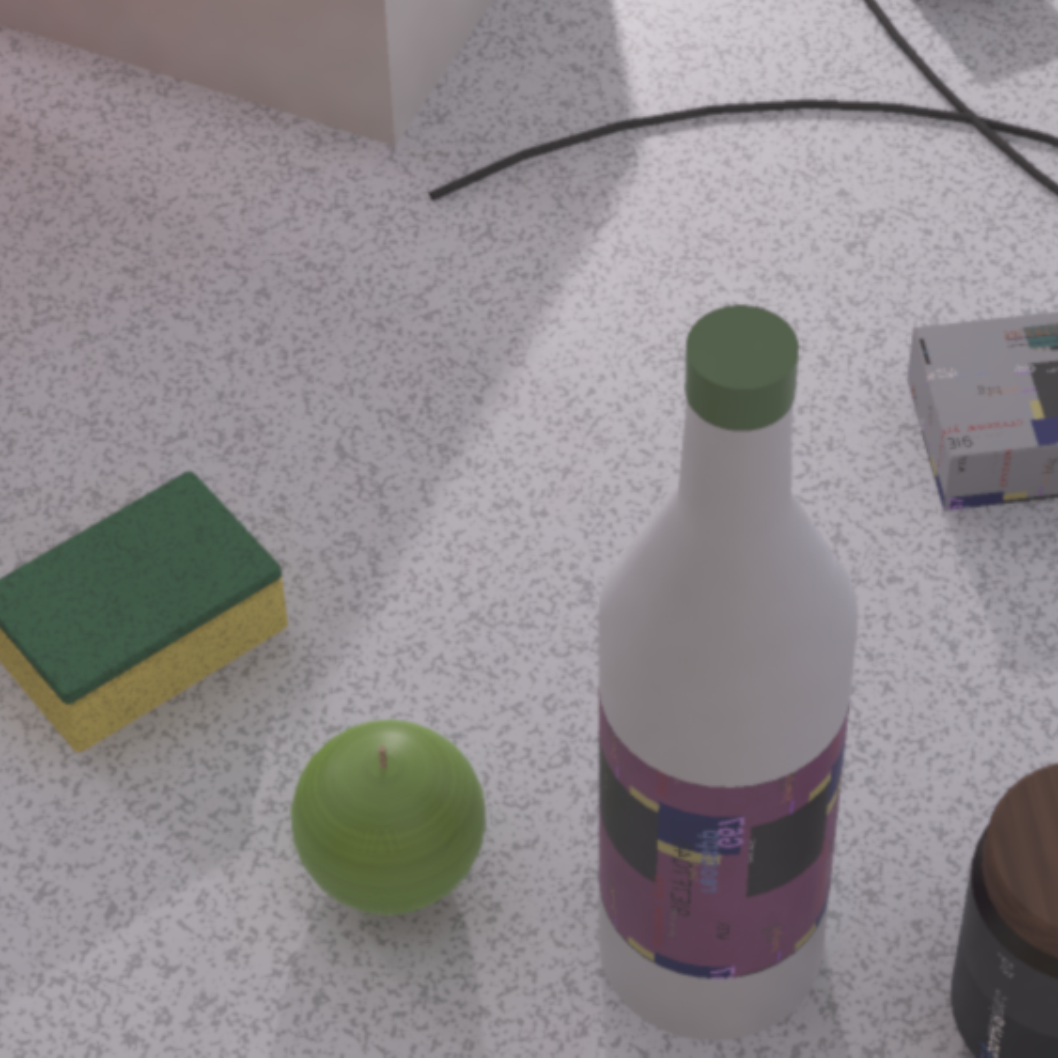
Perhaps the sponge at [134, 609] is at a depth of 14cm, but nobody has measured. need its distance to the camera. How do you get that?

True span ≈ 6.7 cm
Endpoints: (87, 529), (184, 688)
Apparent span = √((184 − 87)² + (688 − 529)²) = 186 px
Focal length ≈ 3110 px
Distance = focal length × true span ÷ apparent span = 3110 × 6.7 ÷ 186 = 112.0 cm
